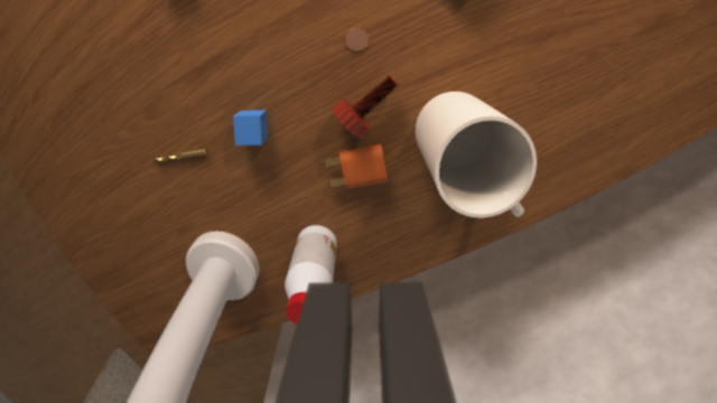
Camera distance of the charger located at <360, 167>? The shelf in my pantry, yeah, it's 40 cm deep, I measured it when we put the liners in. Looks like 35.4 cm.
